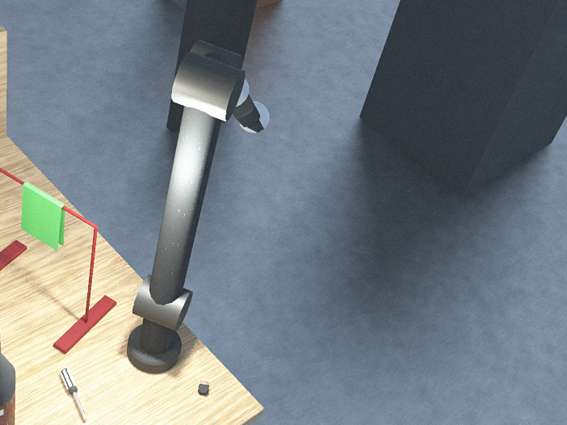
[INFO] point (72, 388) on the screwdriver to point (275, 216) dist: 1.51 m
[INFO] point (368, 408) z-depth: 2.55 m
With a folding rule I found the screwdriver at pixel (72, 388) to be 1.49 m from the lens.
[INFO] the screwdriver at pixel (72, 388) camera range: 1.49 m
